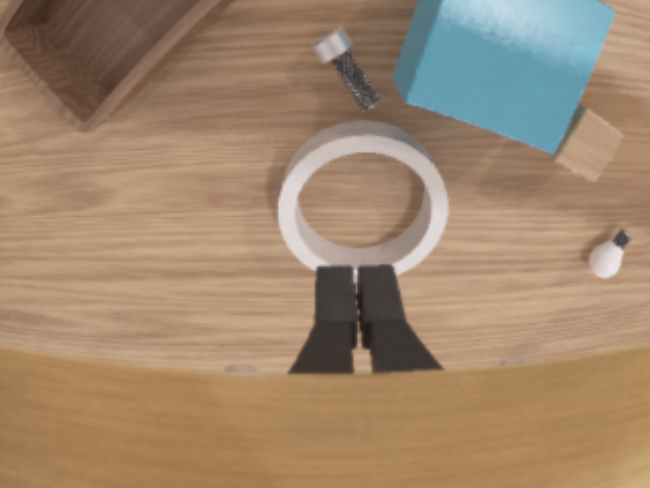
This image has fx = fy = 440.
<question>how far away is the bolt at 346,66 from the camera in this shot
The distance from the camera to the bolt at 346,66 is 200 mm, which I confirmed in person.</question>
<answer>200 mm</answer>
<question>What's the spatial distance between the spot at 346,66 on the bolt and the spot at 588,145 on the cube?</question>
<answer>Approx. 134 mm</answer>
